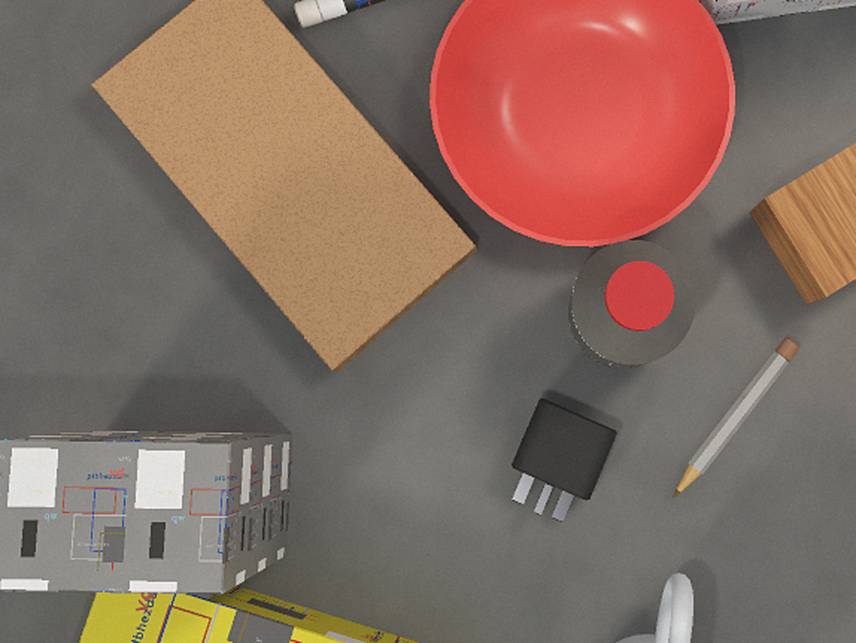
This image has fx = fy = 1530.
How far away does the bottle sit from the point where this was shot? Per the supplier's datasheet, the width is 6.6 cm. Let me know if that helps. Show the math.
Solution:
Actual span = 6.6 cm, as given
Endpoints: (570, 304), (694, 304)
Span in the image = 694 - 570 = 124 px
Depth = focal length * actual span / span in the image = 1530 * 6.6 / 124 = 81.4 cm
